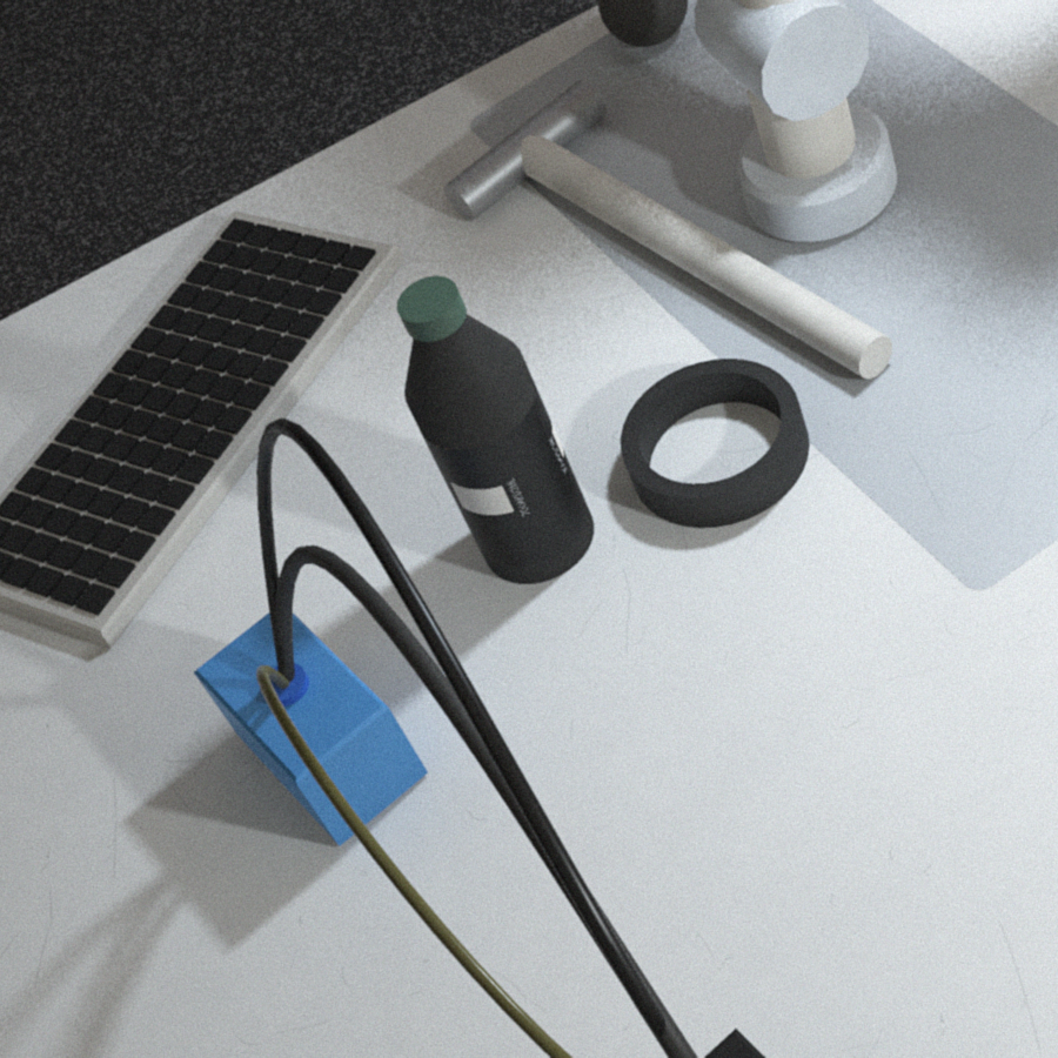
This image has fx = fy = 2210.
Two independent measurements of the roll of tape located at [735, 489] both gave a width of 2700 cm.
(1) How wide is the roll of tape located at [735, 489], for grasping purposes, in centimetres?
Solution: Roughly 9.4 cm. The 2700 cm figure must have the wrong number or unit.
